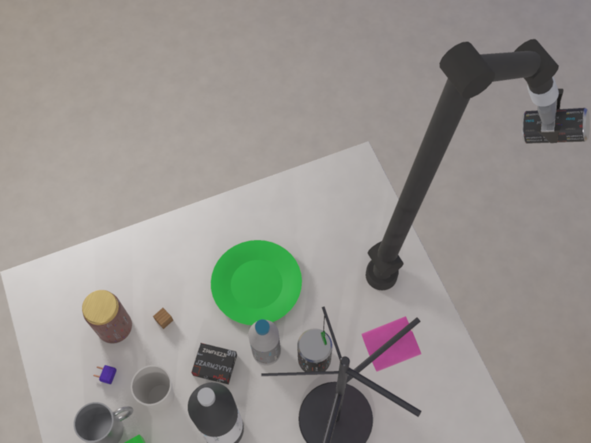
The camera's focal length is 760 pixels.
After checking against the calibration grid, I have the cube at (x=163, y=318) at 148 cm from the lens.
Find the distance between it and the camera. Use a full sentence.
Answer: The distance between the lens and the cube at (x=163, y=318) is 148 cm.
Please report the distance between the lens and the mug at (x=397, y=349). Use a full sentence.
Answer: The mug at (x=397, y=349) is at a depth of 122 cm.
